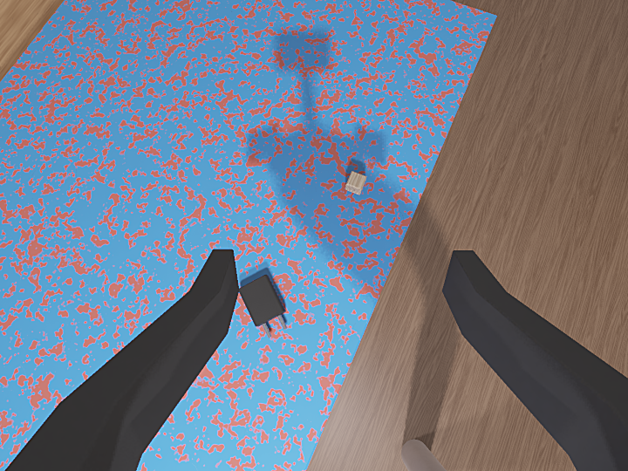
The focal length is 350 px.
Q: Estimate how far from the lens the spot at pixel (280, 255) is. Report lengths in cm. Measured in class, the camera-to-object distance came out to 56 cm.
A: 56 cm
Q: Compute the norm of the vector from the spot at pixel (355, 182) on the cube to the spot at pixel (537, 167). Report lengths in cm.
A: 173.8 cm
